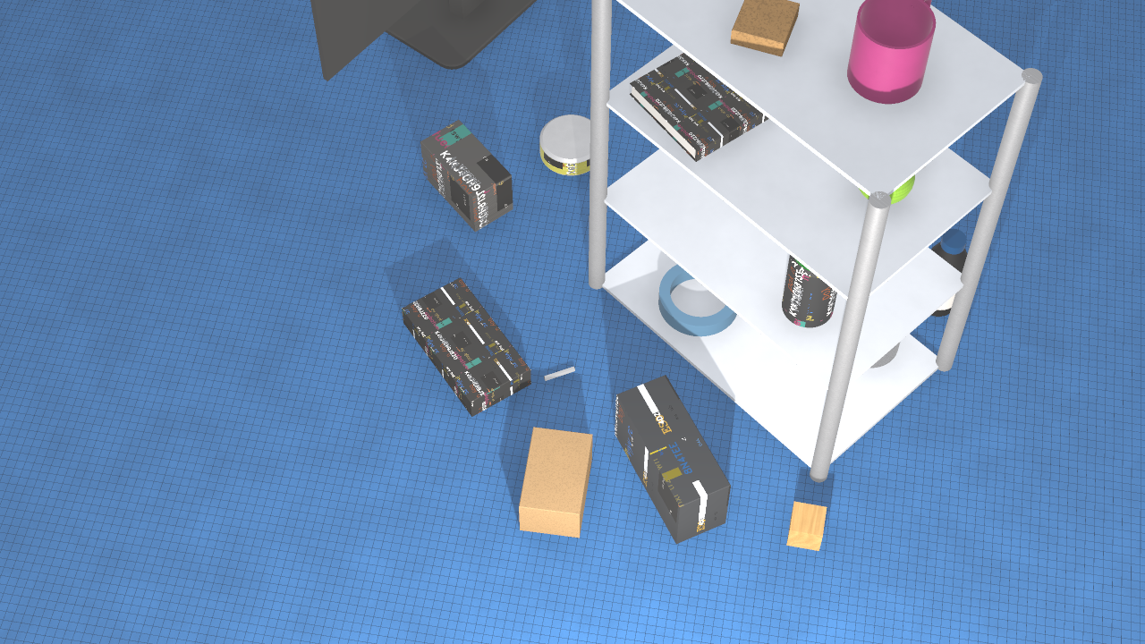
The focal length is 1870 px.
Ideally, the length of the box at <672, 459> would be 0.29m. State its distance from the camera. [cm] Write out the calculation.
Real size ≈ 19.1 cm
Endpoints: (633, 388), (711, 529)
Size in the image = √((711 − 633)² + (529 − 388)²) = 161 px
Depth = focal length × real size ÷ size in the image = 1870 × 19.1 ÷ 161 = 221.8 cm
